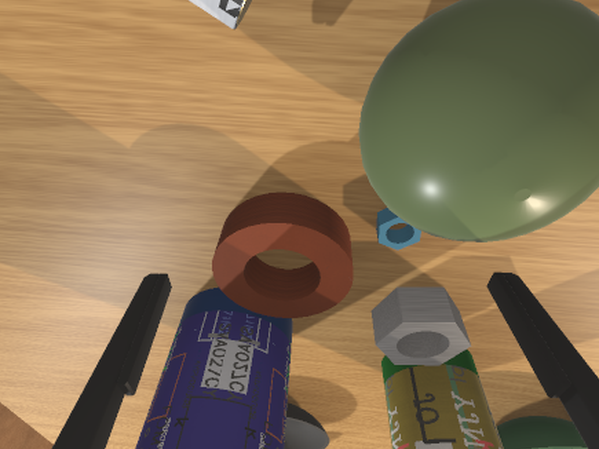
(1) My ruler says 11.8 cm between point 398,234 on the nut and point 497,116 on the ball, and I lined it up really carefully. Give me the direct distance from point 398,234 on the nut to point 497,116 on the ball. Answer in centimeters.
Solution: 11.8 cm
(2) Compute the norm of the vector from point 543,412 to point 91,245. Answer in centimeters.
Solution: 42.7 cm
